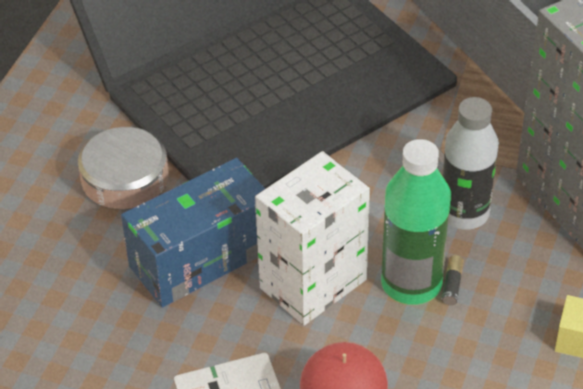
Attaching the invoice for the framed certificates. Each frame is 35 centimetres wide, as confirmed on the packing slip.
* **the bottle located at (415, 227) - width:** 6 centimetres
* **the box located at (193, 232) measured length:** 14 centimetres
